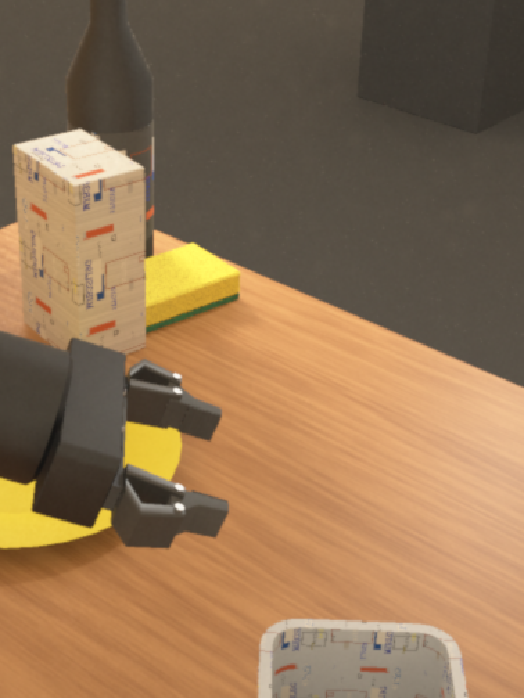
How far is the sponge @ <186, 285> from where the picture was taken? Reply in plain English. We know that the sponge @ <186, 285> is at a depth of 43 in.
It's 43 in, as stated.
